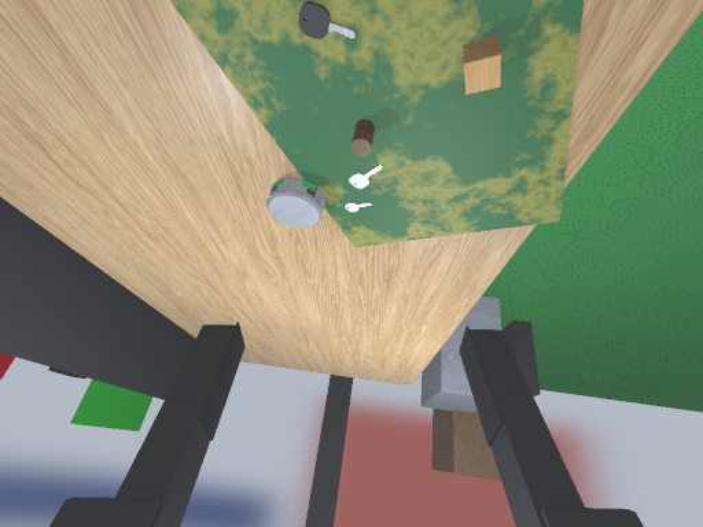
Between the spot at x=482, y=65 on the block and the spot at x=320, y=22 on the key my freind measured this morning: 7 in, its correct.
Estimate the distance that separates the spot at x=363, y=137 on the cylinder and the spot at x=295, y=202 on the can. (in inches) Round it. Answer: 7 in
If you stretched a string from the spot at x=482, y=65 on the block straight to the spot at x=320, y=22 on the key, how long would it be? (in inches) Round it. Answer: 7 in
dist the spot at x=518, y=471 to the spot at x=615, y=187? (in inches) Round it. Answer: 79 in
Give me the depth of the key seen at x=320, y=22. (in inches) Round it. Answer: 14 in
